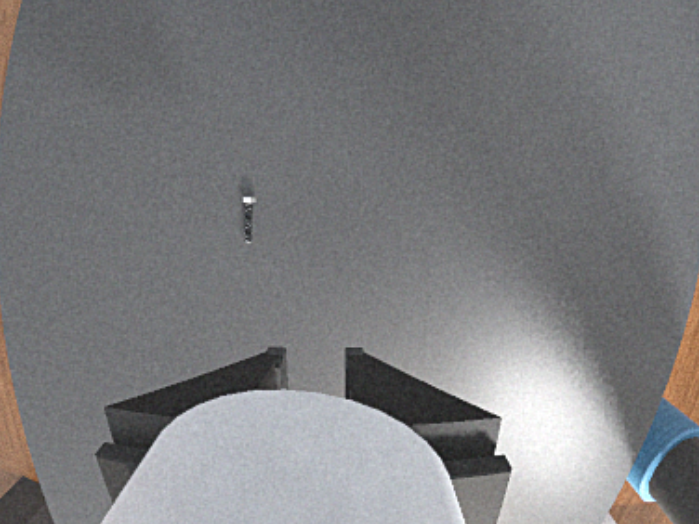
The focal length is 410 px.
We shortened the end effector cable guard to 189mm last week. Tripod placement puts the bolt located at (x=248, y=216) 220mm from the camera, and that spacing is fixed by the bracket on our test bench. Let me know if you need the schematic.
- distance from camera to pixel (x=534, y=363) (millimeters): 244
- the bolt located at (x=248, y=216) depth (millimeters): 220
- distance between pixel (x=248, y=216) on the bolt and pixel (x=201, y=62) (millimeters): 95
